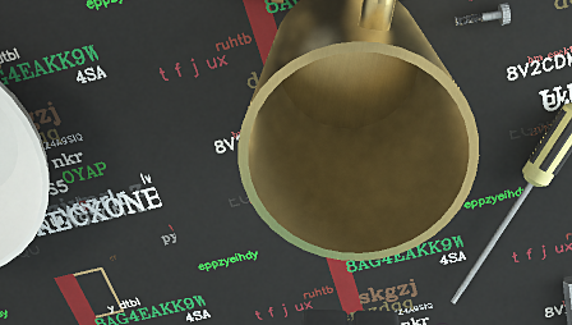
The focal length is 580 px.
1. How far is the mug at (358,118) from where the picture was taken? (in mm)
about 284 mm
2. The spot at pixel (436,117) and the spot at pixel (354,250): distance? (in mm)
about 67 mm
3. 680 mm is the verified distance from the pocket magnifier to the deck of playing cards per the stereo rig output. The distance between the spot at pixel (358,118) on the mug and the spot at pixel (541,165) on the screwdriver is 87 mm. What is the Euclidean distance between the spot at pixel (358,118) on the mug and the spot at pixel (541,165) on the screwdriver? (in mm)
87 mm
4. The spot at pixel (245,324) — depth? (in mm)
about 322 mm
